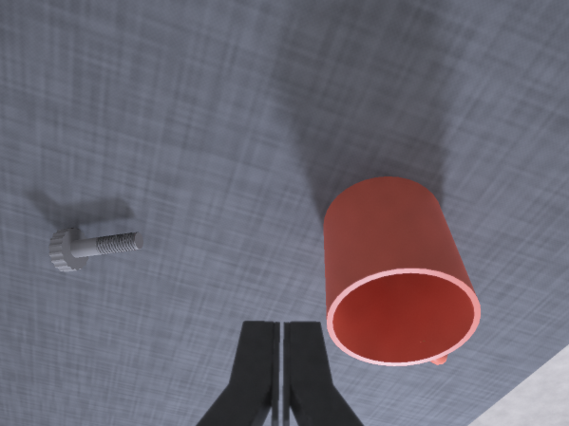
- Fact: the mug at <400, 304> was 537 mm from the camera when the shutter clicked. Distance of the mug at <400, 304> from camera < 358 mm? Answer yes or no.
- No.
